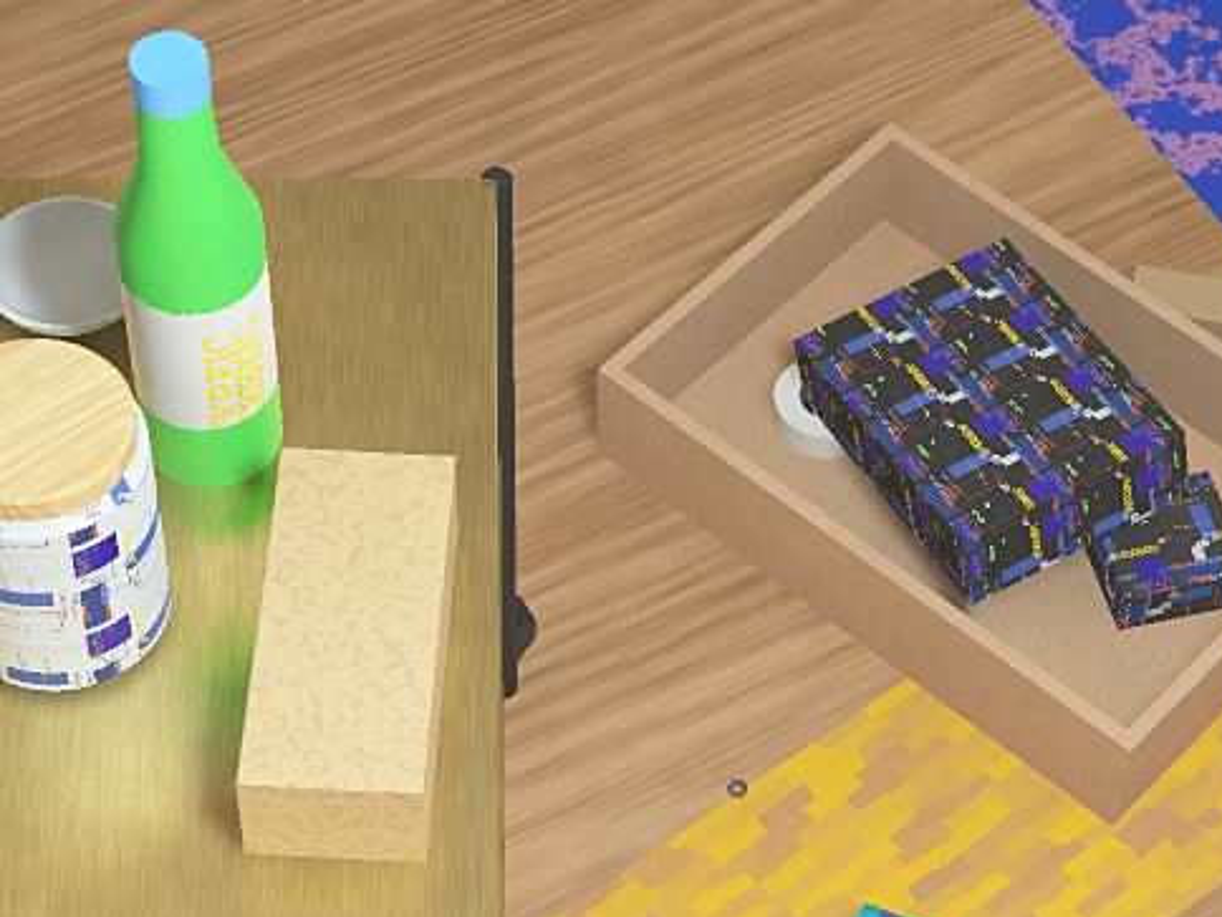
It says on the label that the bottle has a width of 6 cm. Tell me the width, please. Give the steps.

Actual size = 6.0 cm, as given
So the width is 6.0 cm.
